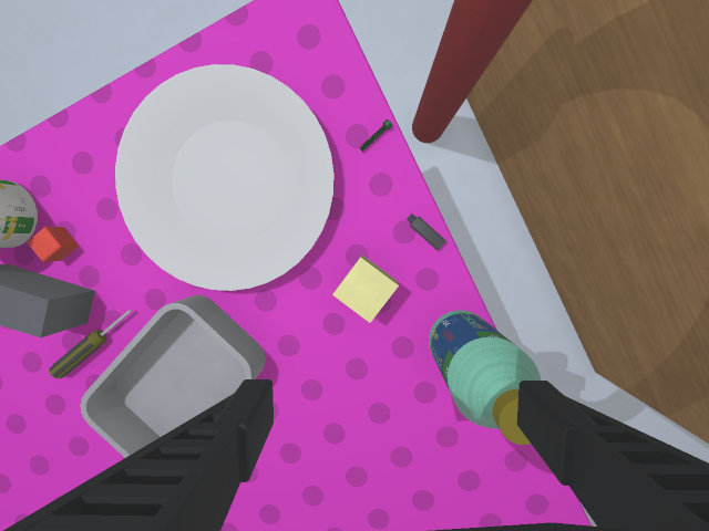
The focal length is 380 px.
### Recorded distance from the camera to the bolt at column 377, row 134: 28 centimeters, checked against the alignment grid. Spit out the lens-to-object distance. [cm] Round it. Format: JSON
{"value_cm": 28}

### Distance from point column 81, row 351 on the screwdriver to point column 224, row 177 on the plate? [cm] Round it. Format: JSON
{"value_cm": 18}

